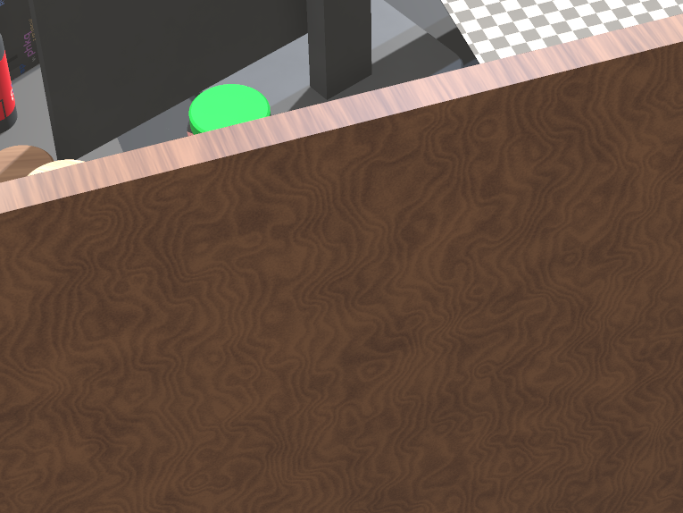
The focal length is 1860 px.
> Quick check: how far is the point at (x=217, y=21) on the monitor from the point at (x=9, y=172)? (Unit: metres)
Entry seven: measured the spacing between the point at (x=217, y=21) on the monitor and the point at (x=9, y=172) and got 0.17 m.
0.17 m
